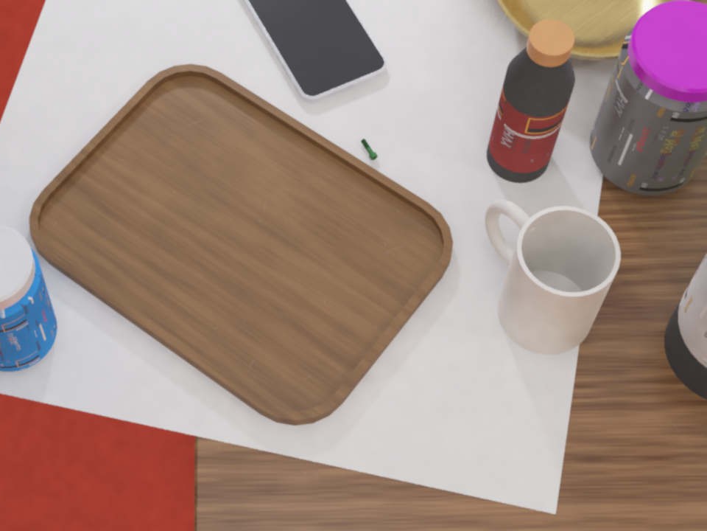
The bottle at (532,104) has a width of 0.047 meters.
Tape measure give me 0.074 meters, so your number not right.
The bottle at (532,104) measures 0.074 meters across.
